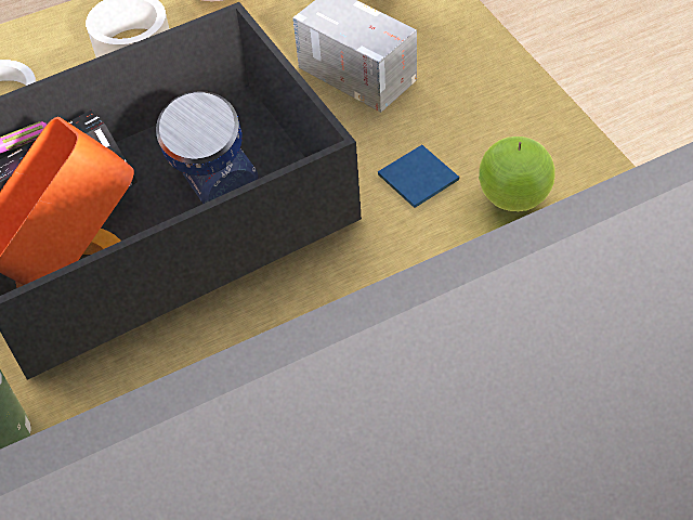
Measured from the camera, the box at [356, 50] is 1.207 metres away.
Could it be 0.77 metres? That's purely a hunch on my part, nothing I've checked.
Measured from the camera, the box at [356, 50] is 1.207 metres away.
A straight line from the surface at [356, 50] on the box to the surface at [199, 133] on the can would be 0.225 metres long.
